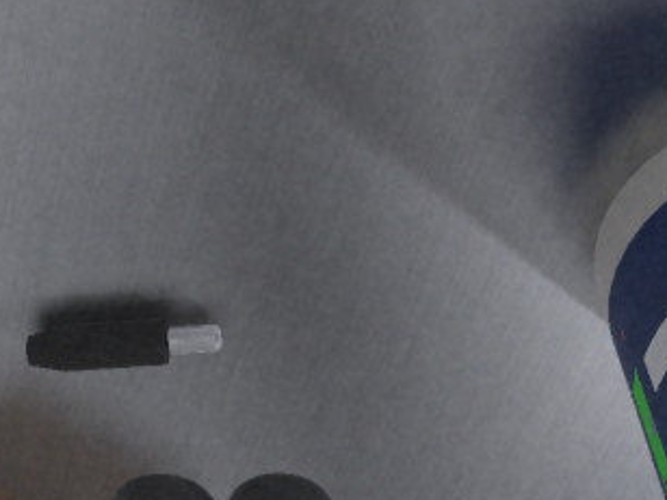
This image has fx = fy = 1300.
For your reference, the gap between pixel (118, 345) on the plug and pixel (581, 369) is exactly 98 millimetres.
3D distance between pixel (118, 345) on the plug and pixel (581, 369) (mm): 98
